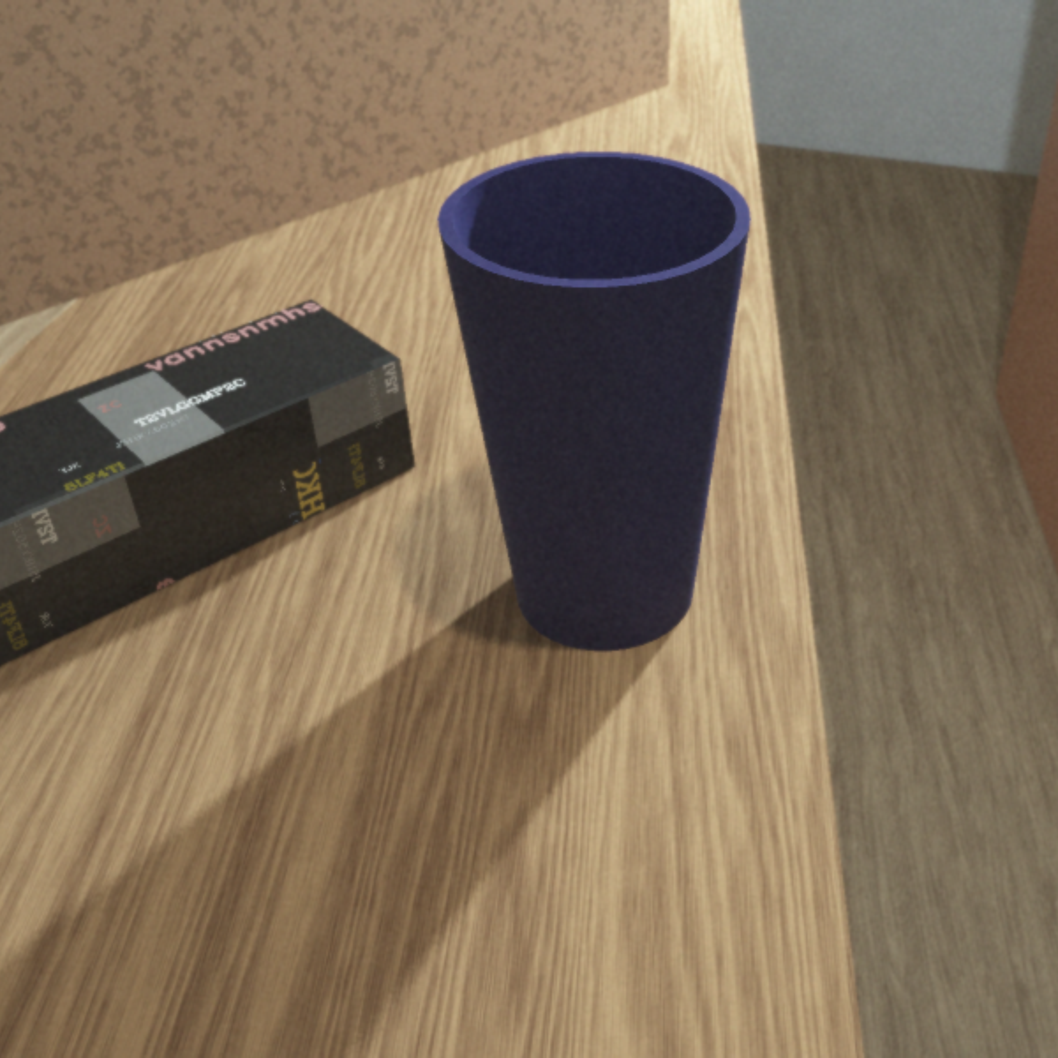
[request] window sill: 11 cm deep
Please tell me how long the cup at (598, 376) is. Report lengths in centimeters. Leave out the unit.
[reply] 11.4
